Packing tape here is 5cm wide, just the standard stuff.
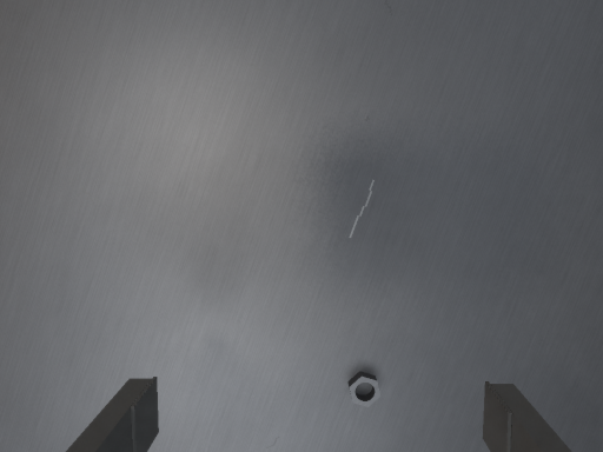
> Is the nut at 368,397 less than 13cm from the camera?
no
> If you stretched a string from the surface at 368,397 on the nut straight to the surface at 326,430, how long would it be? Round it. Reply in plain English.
Close to 2cm.
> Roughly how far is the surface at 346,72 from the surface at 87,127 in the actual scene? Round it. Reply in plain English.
That's roughly 9cm.
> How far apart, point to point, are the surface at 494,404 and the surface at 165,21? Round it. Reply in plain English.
I get 15cm.
